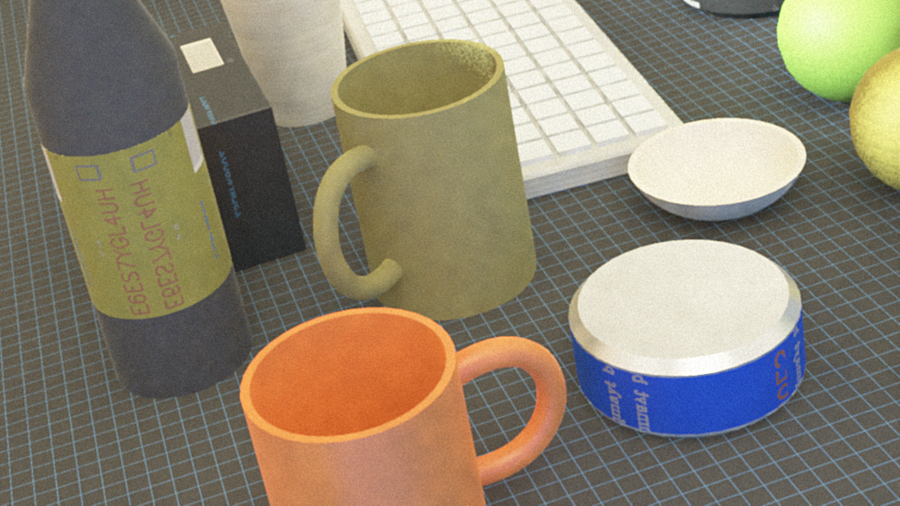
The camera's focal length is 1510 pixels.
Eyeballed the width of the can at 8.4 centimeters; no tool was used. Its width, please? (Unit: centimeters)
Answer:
8.2 centimeters
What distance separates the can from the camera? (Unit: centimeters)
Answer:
53.6 centimeters
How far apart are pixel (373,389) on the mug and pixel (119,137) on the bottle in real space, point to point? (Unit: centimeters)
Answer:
13.7 centimeters
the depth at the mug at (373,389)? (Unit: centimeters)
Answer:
52.8 centimeters
